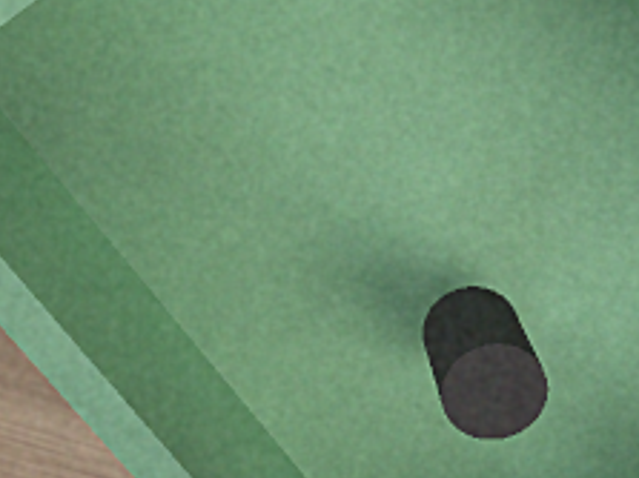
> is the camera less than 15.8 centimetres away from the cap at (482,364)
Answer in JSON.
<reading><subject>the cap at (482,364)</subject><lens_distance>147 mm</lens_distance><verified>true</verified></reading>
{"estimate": true}
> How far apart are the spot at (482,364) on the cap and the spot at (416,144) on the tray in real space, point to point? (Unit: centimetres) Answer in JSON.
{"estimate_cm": 2.9}
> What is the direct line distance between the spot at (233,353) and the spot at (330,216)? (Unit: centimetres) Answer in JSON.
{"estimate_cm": 2.3}
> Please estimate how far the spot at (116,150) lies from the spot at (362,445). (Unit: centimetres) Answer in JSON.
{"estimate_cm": 5.3}
